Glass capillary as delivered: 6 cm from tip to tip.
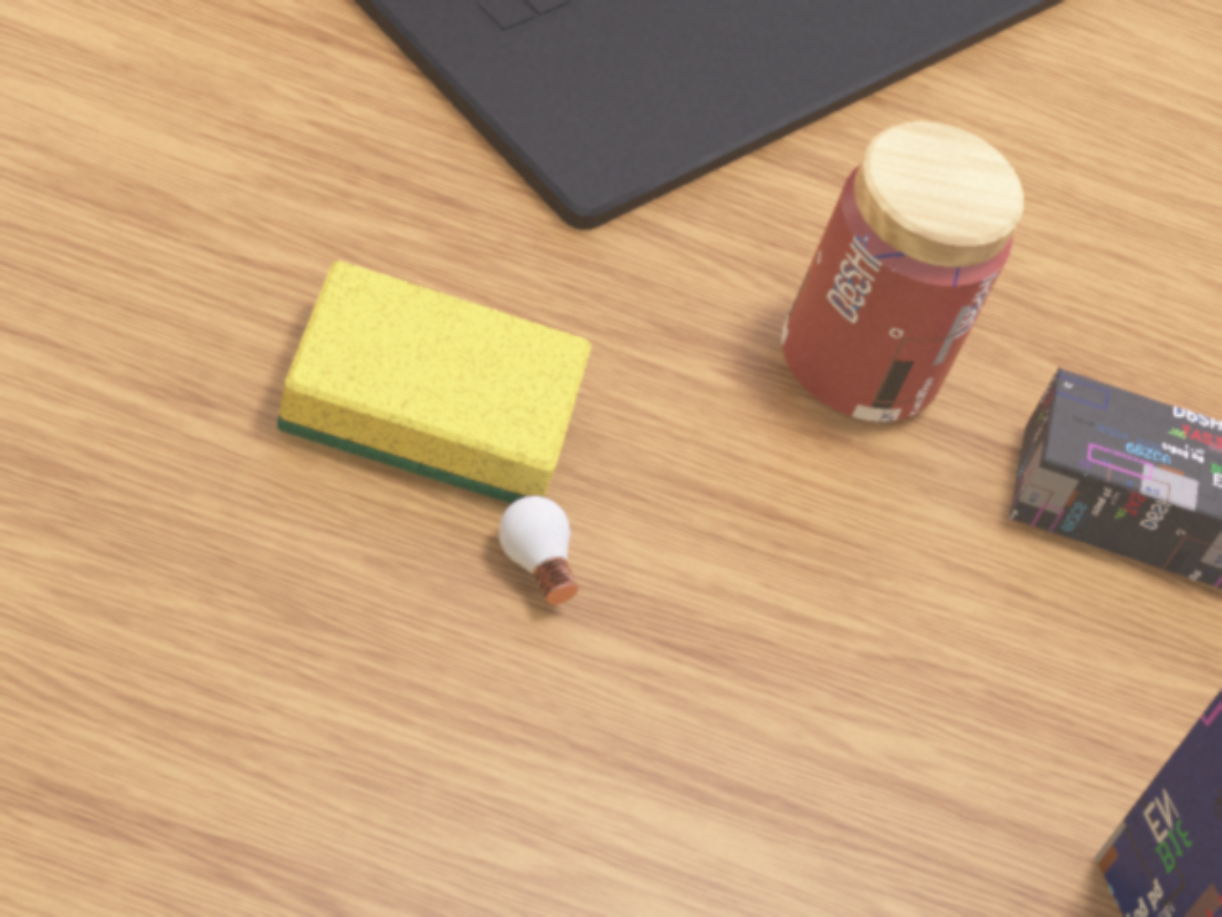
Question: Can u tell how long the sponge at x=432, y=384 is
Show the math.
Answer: Depth ≈ 90.6 cm
Opposite edges: (300, 343), (565, 427)
Apparent size = √((565 − 300)² + (427 − 343)²) = 278 px
Focal length ≈ 2640 px
True size = depth × apparent size ÷ focal length = 90.6 × 278 ÷ 2640 = 9.5 cm
